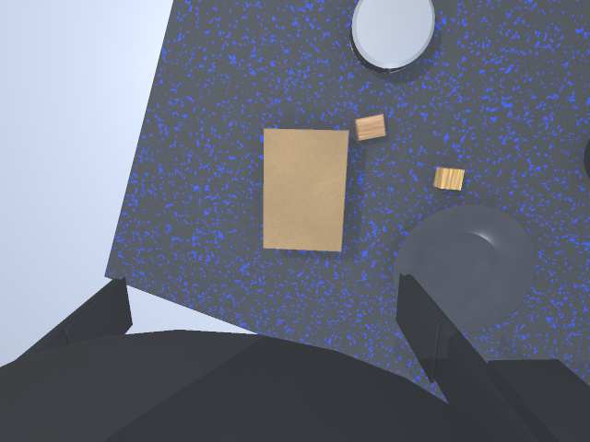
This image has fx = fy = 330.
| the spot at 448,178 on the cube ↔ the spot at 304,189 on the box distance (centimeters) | 17 |
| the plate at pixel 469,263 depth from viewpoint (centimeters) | 42 |
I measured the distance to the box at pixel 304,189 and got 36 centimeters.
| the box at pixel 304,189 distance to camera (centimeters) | 36 |
